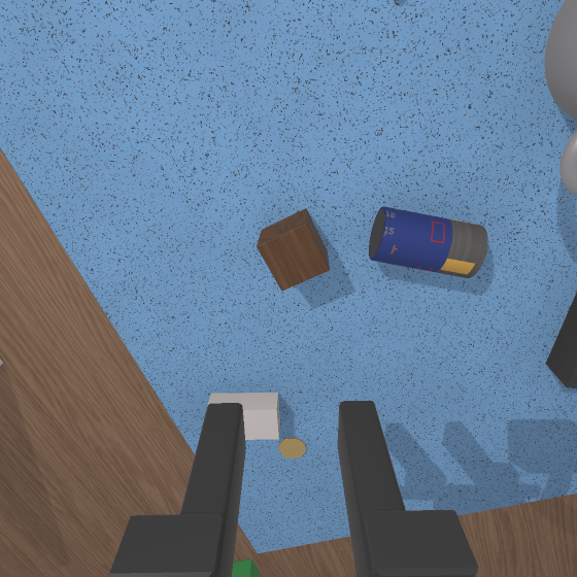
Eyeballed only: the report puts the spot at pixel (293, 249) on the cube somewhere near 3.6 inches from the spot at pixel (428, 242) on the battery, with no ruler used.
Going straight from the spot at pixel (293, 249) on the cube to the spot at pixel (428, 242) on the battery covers 3 inches.
